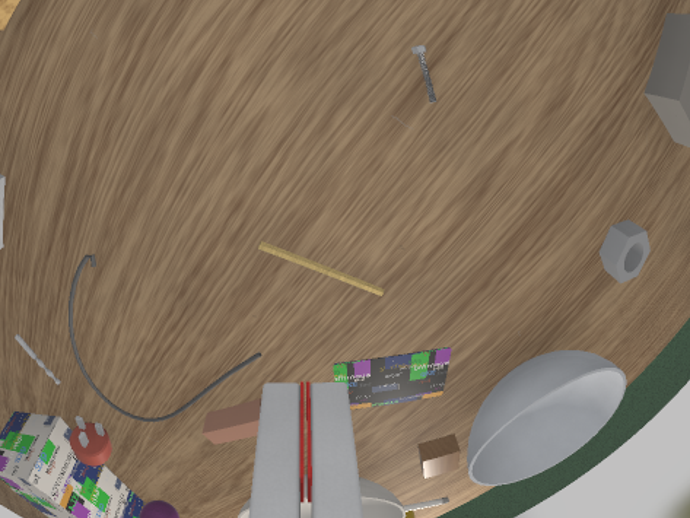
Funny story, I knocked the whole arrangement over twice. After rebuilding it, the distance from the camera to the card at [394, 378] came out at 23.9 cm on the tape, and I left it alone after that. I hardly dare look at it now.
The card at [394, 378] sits 23.9 cm from the camera.
